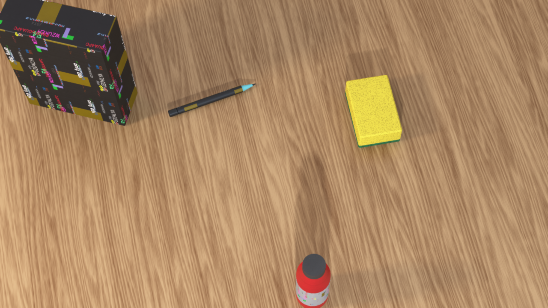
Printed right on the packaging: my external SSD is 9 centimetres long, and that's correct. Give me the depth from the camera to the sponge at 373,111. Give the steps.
Actual size ≈ 10.3 cm
Edge pixels: (365, 77), (381, 144)
Size in the image = √((381 - 365)² + (144 - 77)²) = 69 px
Focal length ≈ 970 px
Depth = focal length · actual size / size in the image = 970 · 10.3 / 69 = 144.8 cm
